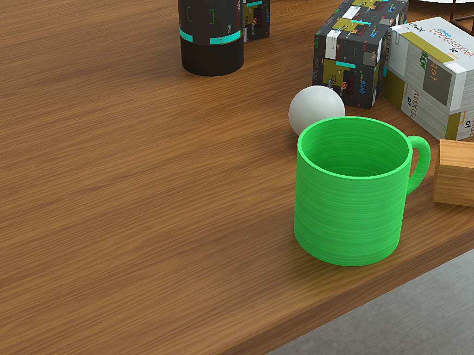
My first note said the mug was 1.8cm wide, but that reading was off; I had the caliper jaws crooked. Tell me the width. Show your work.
Depth ≈ 57.9 cm
Edge pixels: (296, 168), (403, 211)
Apparent span = √((403 − 296)² + (211 − 168)²) = 115 px
Focal length ≈ 720 px
True span = depth × apparent span ÷ focal length = 57.9 × 115 ÷ 720 = 9.2 cm
